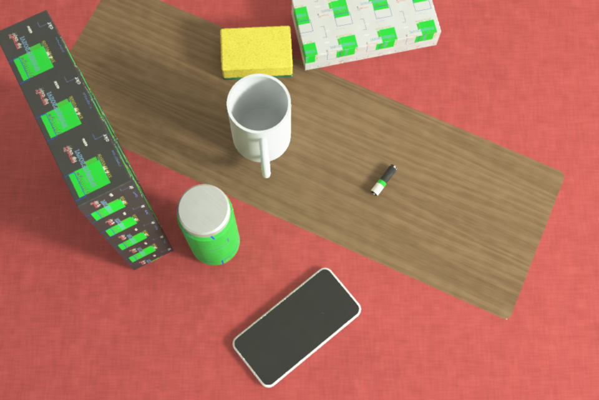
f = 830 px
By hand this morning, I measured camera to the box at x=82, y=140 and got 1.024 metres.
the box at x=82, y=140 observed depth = 1.024 metres
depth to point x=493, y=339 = 1.351 metres
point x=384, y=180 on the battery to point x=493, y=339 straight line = 0.317 metres
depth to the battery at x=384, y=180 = 1.408 metres
